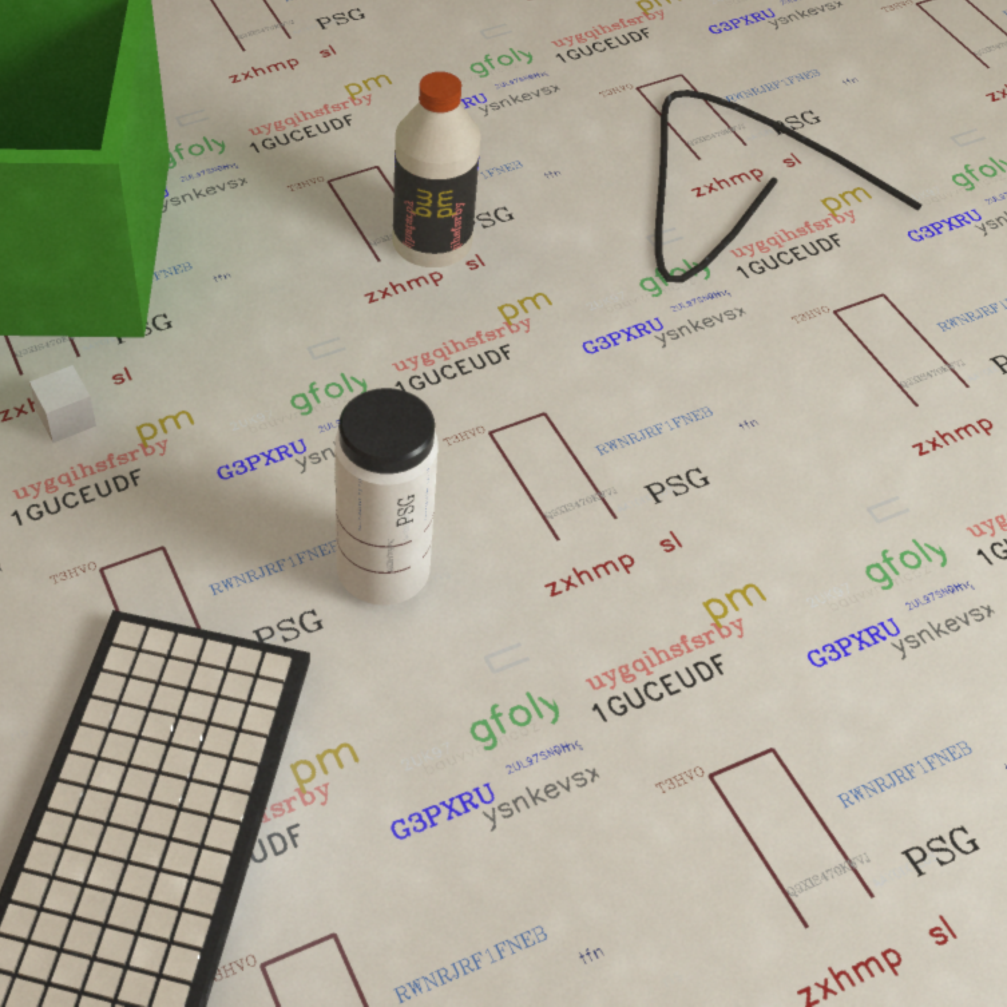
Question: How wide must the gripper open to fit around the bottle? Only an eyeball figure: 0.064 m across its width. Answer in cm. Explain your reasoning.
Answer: Depth ≈ 115.9 cm
Endpoints: (395, 168), (478, 170)
Size in the image = √((478 − 395)² + (170 − 168)²) = 83 px
Focal length ≈ 1590 px
Real size = depth × size in the image / focal length = 115.9 × 83 / 1590 = 6.1 cm
